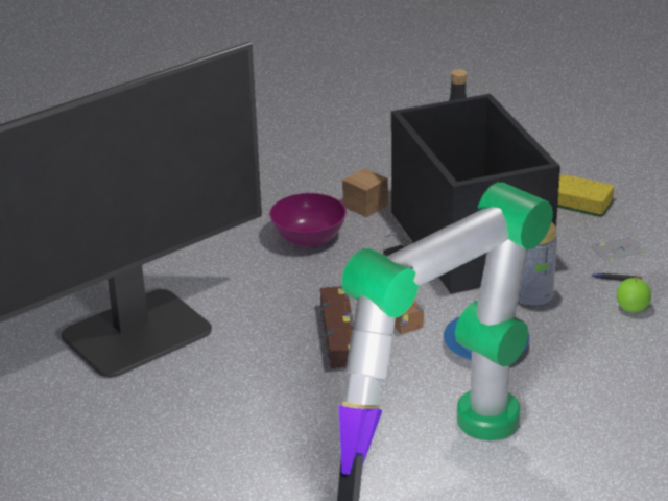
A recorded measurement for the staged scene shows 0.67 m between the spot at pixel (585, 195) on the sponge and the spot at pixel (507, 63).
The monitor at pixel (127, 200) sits 2.39 m from the camera.
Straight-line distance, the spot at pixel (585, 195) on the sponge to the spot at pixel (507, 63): 0.67 m.
